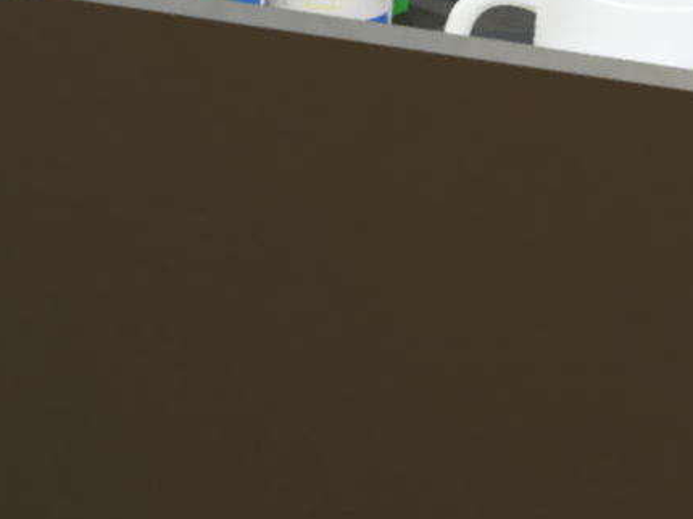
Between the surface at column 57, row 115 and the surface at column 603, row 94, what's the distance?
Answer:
0.6 ft
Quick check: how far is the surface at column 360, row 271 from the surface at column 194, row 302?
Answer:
0.2 ft
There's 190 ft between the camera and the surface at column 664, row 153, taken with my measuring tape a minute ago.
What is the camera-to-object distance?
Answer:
That 190 ft doesn't fit this picture. I'd estimate 5.6 ft.
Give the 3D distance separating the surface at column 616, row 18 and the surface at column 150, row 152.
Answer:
1.4 ft
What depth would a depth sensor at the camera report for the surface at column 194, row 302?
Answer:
5.8 ft
